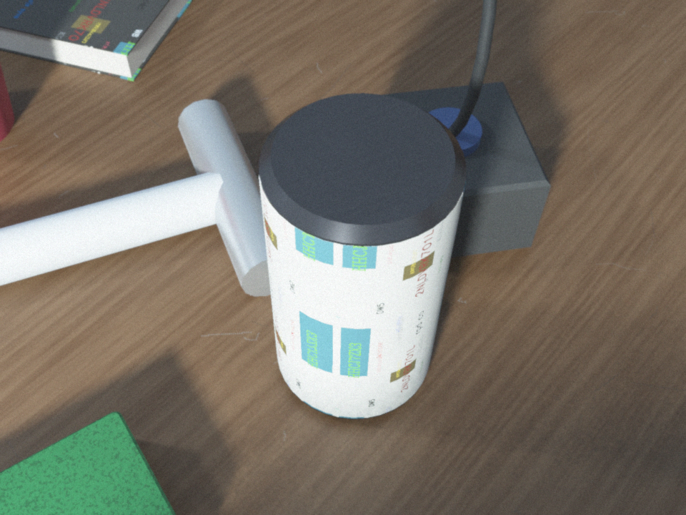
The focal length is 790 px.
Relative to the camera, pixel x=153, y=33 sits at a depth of 46.6 centimeters.
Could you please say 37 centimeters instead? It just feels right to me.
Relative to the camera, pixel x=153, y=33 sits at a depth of 46.6 centimeters.
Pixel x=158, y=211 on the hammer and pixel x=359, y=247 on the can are 15.9 centimeters apart.
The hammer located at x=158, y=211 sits 36.2 centimeters from the camera.
